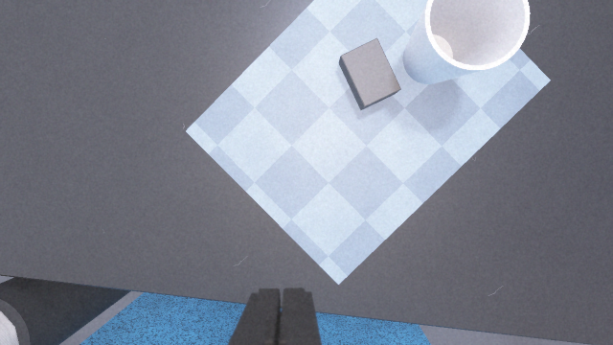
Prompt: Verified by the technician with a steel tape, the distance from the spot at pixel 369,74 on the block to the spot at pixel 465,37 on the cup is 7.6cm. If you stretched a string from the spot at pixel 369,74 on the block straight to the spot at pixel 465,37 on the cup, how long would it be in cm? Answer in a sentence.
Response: It's 7.6cm.

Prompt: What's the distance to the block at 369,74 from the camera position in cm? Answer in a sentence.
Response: The camera is 27.6cm from the block at 369,74.

